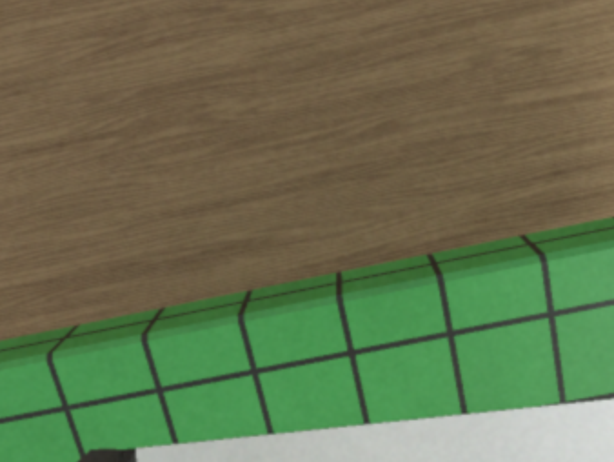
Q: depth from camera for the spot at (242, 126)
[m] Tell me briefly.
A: The depth of the spot at (242, 126) is 1.044 m.
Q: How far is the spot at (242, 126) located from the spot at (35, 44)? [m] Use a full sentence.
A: From the spot at (242, 126) to the spot at (35, 44) it is 0.316 m.
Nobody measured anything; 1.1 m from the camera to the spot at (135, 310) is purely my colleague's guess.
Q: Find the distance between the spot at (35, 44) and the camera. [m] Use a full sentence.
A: Seen from the camera, the spot at (35, 44) lies at a depth of 1.03 m.
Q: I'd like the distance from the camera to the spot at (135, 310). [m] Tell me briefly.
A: The scene depth at the spot at (135, 310) is 1.119 m.
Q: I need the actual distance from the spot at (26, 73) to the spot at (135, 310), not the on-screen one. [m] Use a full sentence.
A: The spot at (26, 73) and the spot at (135, 310) are 0.387 m apart.
